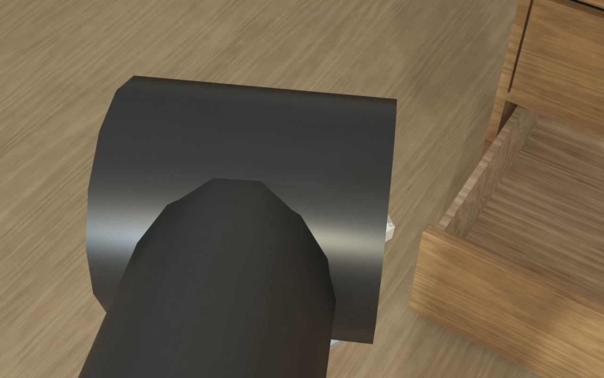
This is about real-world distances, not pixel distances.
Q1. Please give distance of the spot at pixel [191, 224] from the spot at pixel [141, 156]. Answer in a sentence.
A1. The 3D distance between the spot at pixel [191, 224] and the spot at pixel [141, 156] comes to 1.5 in.

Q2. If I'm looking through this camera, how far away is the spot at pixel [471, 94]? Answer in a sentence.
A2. The scene depth at the spot at pixel [471, 94] is 41.5 in.

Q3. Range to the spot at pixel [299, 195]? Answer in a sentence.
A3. The distance between the lens and the spot at pixel [299, 195] is 10.7 in.

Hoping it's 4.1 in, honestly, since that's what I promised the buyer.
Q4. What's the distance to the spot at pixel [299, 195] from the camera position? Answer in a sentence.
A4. The range from the camera to the spot at pixel [299, 195] is 10.7 in.

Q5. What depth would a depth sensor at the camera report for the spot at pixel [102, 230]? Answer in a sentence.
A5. Relative to the camera, the spot at pixel [102, 230] sits at a depth of 11 in.

